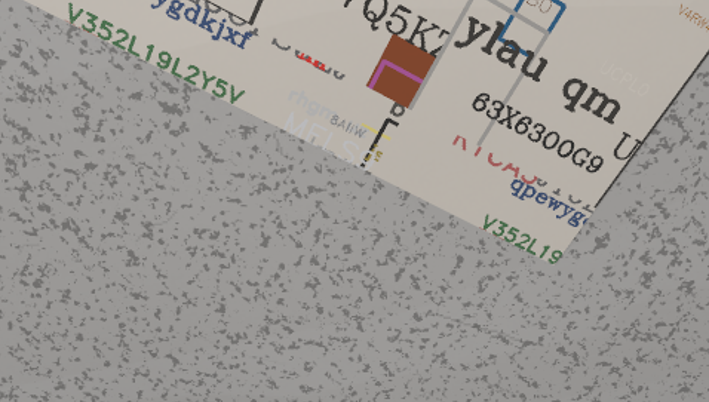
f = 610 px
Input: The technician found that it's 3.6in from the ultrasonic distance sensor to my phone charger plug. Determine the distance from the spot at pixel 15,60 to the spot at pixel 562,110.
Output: approx 3.3in
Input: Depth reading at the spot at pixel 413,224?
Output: Approximately 4.1in.
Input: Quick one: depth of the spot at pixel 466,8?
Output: I'd say 3.5in.
